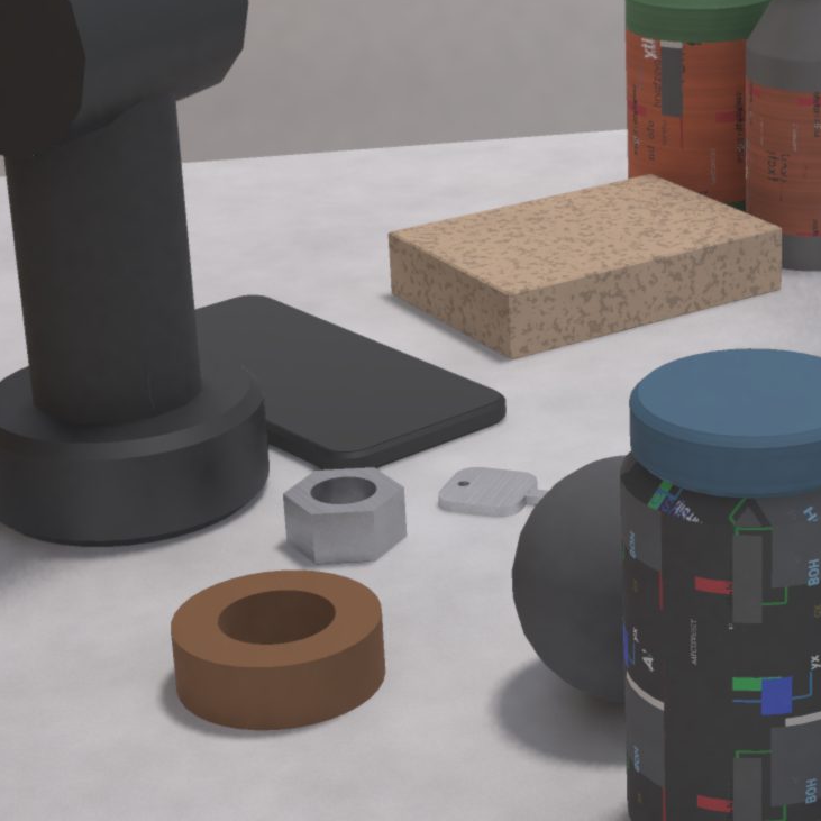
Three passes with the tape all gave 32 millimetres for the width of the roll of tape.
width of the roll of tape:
32 millimetres
